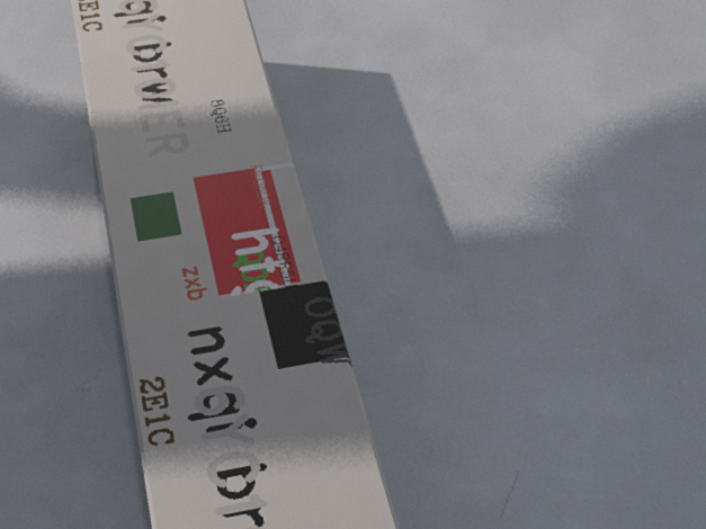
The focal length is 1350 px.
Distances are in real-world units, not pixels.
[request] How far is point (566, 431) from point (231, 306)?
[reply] That's roughly 8.5cm.
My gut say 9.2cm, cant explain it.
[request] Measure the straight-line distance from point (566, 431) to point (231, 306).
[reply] I get 8.5cm.
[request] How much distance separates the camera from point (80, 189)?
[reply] I'd say 36.4cm.
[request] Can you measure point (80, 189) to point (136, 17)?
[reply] Straight line: 4.9cm.
